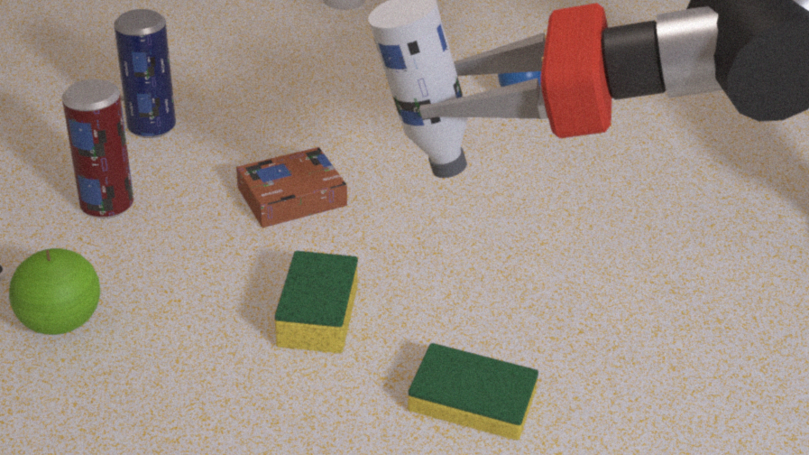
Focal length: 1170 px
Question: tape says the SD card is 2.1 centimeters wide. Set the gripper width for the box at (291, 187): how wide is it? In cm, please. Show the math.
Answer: Distance ≈ 117.0 cm
Endpoints: (245, 198), (338, 174)
Apparent size = √((338 − 245)² + (198 − 174)²) = 96 px
Physical size = distance × apparent size ÷ focal length = 117.0 × 96 ÷ 1170 = 9.6 cm
